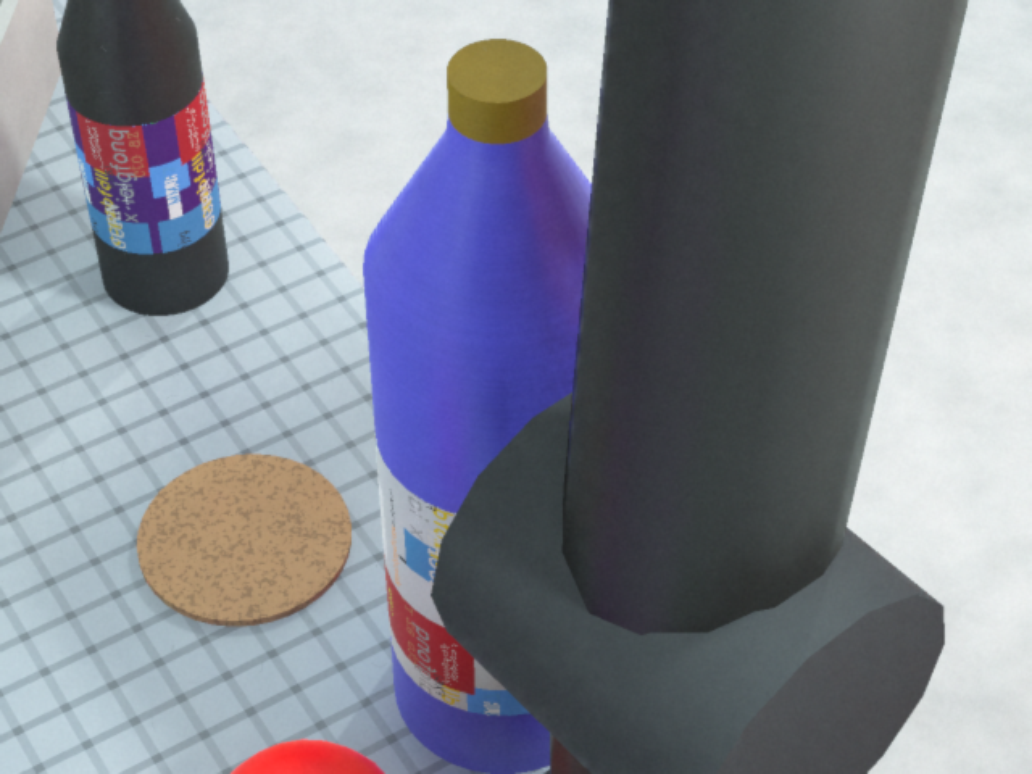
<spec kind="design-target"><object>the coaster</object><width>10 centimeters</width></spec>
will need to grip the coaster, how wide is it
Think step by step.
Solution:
Depth ≈ 91.5 cm
Opposite edges: (137, 548), (351, 532)
Span in pixels = sqrt((351 - 137)^2 + (548 - 532)^2) = 215 px
Focal length ≈ 2170 px
True span = depth * span in pixels / focal length = 91.5 * 215 / 2170 = 9.1 cm
